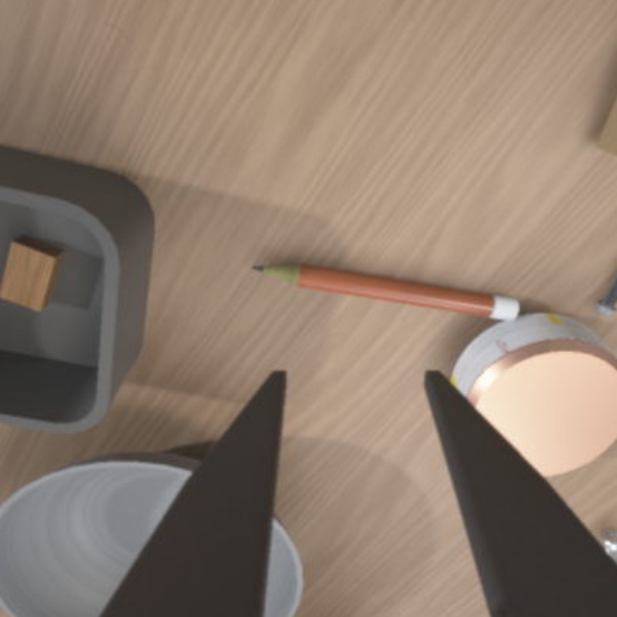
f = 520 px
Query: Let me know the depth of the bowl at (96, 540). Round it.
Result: About 14 inches.
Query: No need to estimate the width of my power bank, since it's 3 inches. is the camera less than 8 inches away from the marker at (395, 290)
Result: No
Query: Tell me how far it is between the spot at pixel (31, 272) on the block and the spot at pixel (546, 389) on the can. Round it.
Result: It's about 10 inches.
